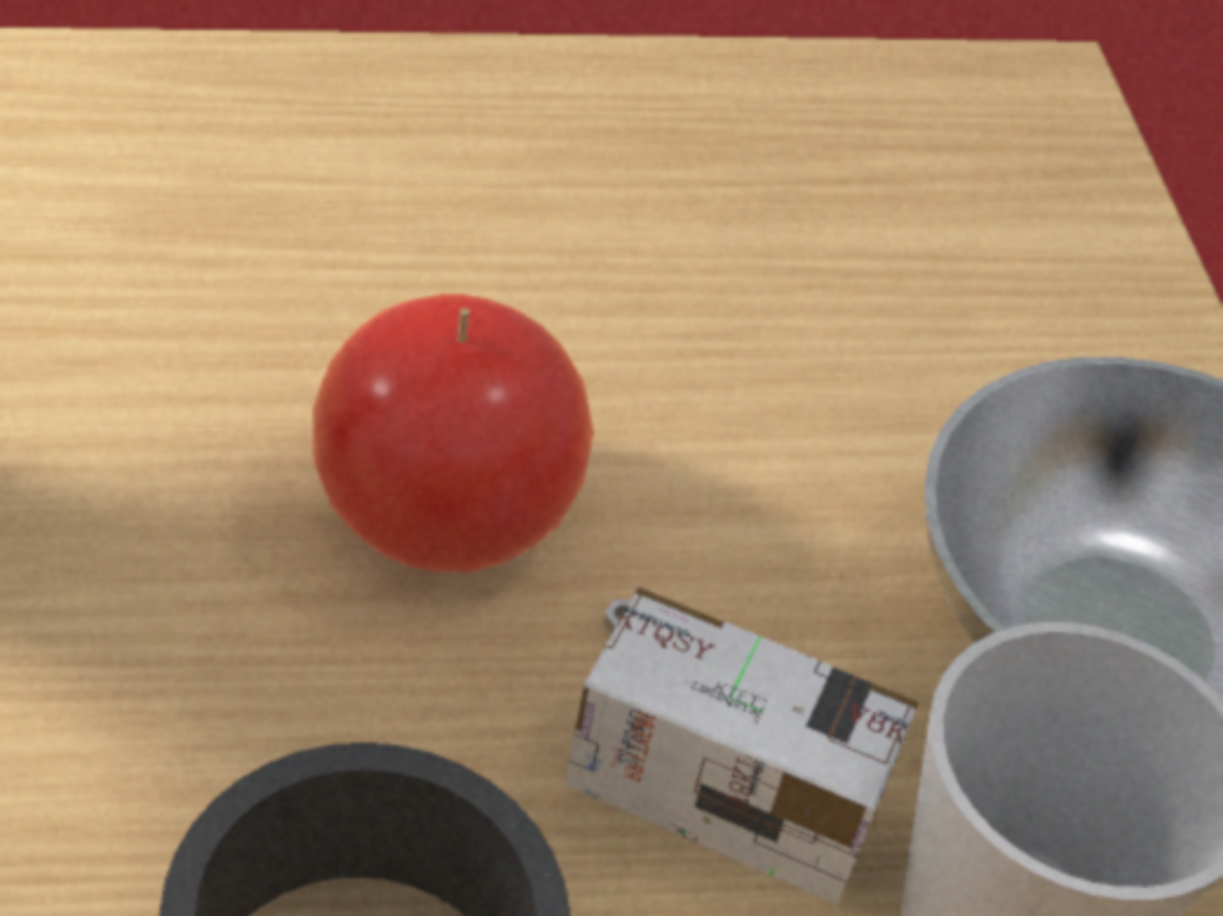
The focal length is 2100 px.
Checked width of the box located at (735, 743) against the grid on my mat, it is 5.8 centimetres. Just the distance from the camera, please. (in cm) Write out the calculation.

Physical size = 5.8 cm (as stated)
Opposite edges: (585, 682), (876, 802)
Size in pixels = √((876 - 585)² + (802 - 682)²) = 315 px
Depth = focal length · physical size / size in pixels = 2100 · 5.8 / 315 = 38.7 cm
